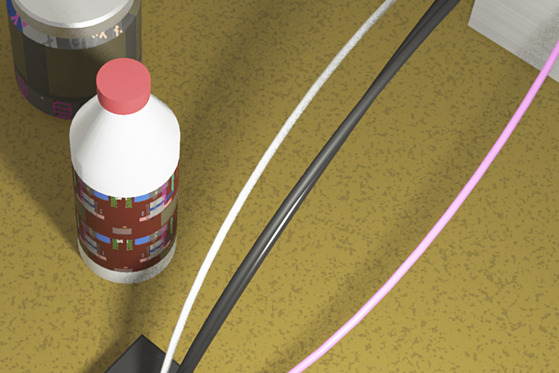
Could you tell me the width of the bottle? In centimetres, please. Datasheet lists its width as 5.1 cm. 5.1
